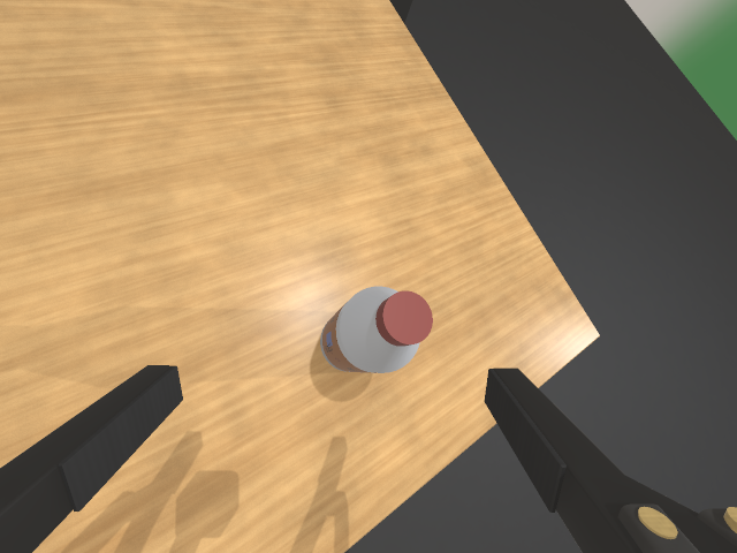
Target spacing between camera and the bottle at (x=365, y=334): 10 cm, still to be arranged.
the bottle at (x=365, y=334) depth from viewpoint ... 17 cm.
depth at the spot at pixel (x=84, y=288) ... 24 cm.
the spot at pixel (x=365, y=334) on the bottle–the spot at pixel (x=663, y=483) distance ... 199 cm.
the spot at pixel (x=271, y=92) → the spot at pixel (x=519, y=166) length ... 173 cm.
